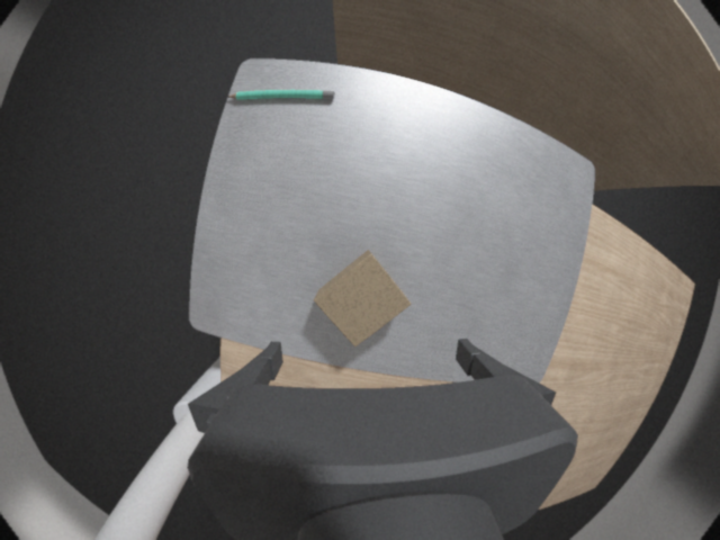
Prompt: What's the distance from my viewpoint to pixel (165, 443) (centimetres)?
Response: 22.9 cm

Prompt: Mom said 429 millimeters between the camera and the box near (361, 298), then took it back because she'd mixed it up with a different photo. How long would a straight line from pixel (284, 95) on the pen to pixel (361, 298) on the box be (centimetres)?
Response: 24 cm

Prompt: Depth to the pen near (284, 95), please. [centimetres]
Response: 25.1 cm

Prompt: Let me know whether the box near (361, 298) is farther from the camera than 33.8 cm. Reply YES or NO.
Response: NO

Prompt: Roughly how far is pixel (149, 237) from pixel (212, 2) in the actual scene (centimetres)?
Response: 120.5 cm

